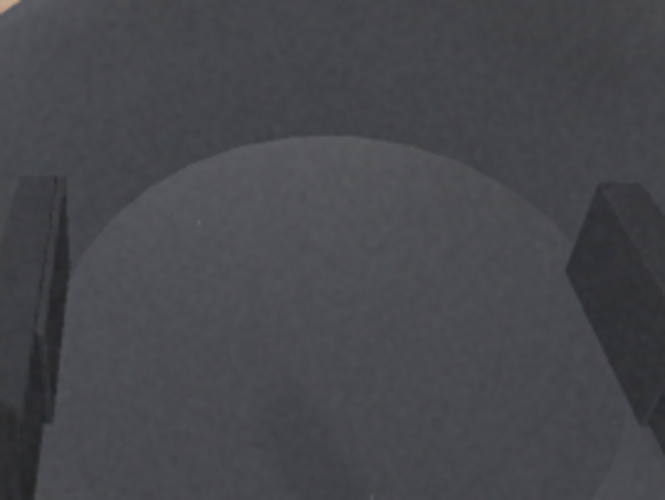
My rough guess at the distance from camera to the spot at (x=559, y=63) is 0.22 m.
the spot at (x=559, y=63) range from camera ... 0.17 m
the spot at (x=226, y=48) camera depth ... 0.17 m
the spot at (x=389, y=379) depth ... 0.22 m
